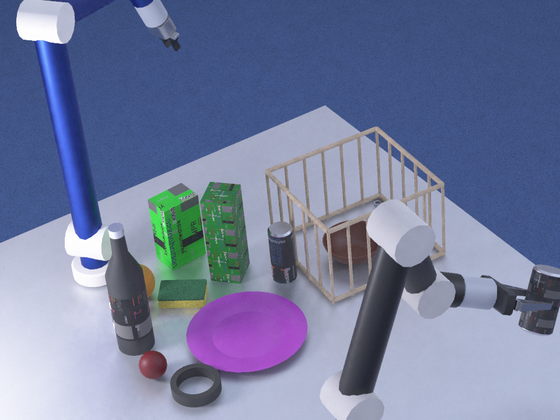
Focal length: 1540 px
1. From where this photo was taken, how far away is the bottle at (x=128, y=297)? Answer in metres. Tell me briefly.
About 3.04 meters.
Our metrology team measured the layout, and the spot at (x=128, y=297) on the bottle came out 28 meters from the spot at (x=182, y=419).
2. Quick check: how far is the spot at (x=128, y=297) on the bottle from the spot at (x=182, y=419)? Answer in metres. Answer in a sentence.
That 28 meters doesn't fit this picture. I'd estimate 0.27 meters.
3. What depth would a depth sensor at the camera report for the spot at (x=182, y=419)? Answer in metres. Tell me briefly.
Somewhere near 2.98 meters.
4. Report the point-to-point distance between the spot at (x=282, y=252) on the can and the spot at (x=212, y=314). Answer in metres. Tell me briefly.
Somewhere around 0.2 meters.
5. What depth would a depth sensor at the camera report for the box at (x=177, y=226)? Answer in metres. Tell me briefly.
Depth: 3.29 meters.
